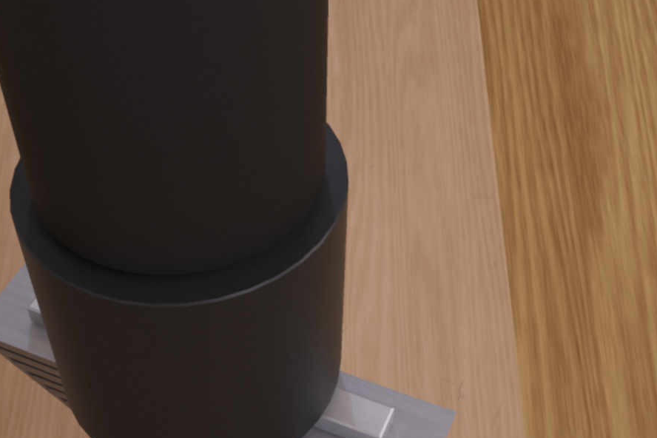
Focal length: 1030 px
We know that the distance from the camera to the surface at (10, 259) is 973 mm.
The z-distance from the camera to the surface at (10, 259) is 973 mm.
